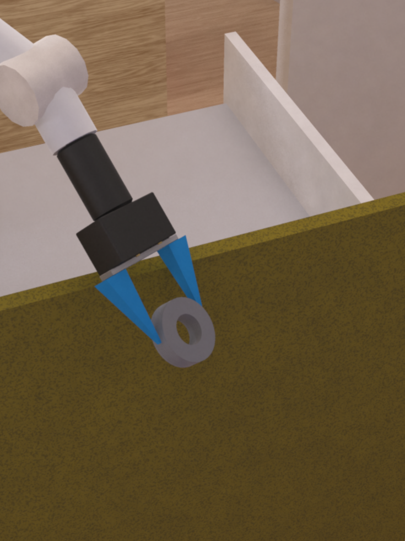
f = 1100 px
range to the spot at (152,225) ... 1074 mm
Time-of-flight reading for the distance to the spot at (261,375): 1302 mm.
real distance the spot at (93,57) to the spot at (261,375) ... 1067 mm
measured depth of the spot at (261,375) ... 1302 mm
